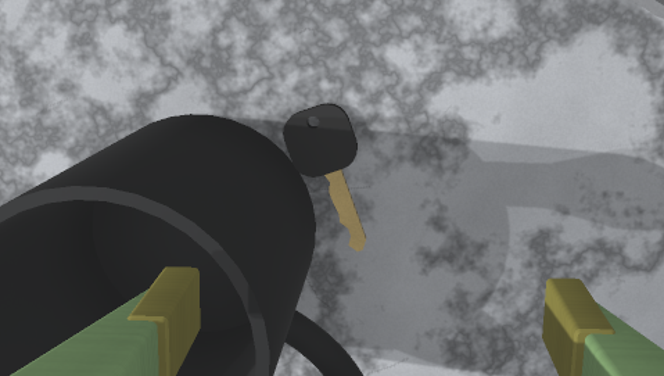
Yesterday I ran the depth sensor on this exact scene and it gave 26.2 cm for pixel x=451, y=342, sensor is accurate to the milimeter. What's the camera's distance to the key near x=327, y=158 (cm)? 24.5
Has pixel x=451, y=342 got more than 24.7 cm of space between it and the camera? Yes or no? yes
